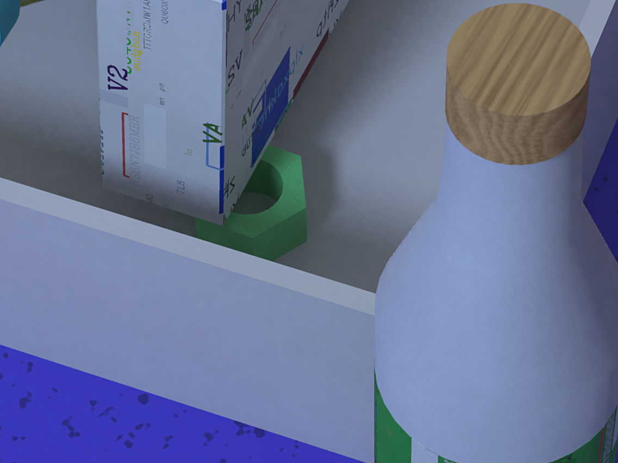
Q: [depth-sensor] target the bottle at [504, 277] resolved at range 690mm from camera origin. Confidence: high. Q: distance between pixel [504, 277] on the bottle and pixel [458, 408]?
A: approx. 41mm
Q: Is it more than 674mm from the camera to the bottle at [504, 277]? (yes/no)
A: yes
